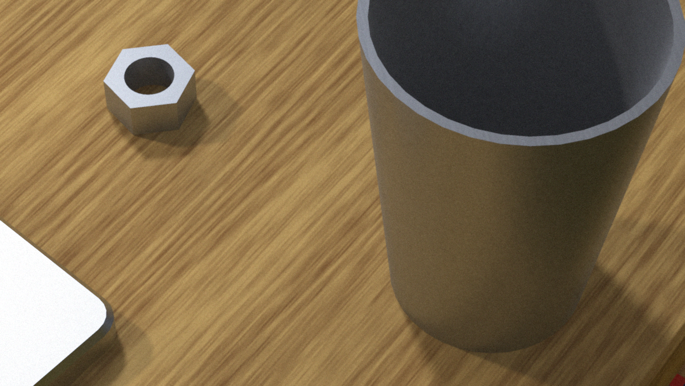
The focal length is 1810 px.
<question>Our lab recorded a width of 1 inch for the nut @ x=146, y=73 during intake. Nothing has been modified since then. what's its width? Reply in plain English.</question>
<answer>From what you told me, 1 inch.</answer>
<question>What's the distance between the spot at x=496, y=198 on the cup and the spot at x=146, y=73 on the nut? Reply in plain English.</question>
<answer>It comes to 5.9 inches.</answer>
